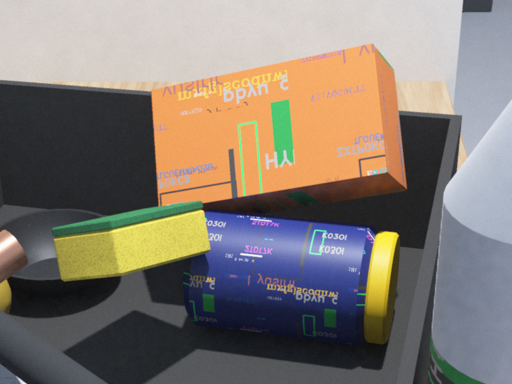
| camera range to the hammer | 24.3 inches. |
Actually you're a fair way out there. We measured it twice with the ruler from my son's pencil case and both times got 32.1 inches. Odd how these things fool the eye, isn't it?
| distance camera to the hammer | 32.1 inches. |
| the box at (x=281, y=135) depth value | 43.3 inches. |
